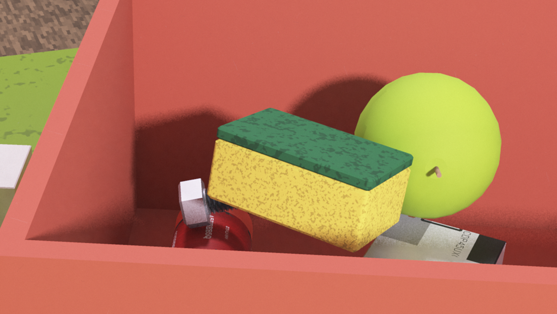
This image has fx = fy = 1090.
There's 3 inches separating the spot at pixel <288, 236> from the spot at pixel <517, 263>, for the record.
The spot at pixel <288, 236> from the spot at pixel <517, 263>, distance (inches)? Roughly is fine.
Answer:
3 inches
